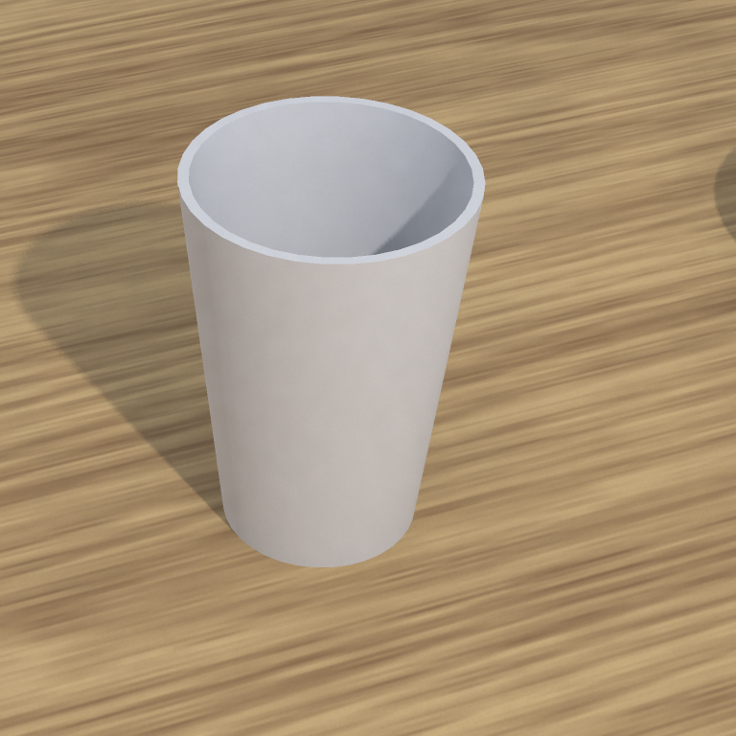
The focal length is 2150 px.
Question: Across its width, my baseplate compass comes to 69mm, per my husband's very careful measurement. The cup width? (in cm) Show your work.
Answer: Depth ≈ 57.9 cm
Opposite edges: (195, 302), (447, 357)
Span in pixels = √((447 − 195)² + (357 − 302)²) = 258 px
Real span = depth × span in pixels / focal length = 57.9 × 258 / 2150 = 6.9 cm
